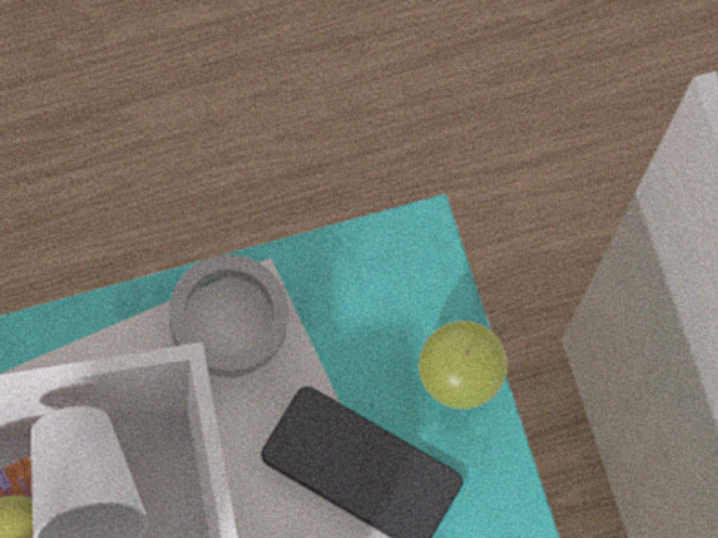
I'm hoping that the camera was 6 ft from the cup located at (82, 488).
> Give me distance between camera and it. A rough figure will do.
7 ft
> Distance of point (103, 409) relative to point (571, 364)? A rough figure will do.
3 ft
